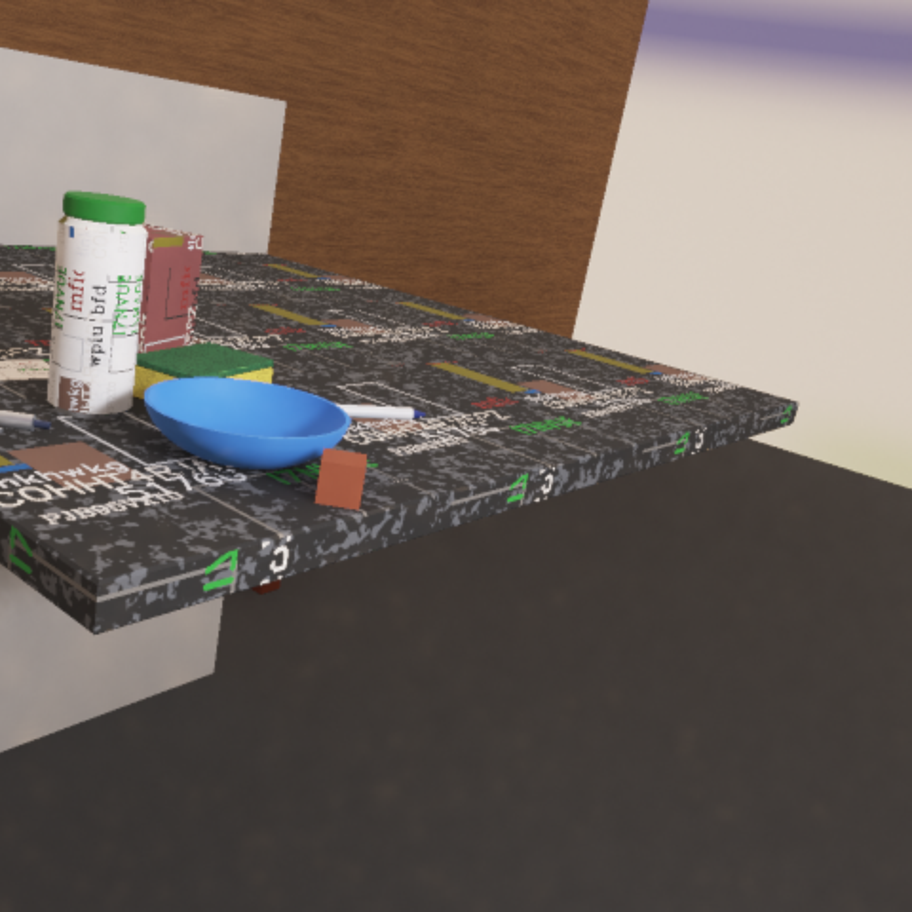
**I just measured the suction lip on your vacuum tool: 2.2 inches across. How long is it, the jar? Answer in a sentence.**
Along its longest axis, the jar measures 6.1 inches.

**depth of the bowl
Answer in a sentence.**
The camera is separated from the bowl by 28.5 inches.

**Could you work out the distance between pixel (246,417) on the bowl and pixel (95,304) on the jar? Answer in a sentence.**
Pixel (246,417) on the bowl and pixel (95,304) on the jar are 5.3 inches apart.

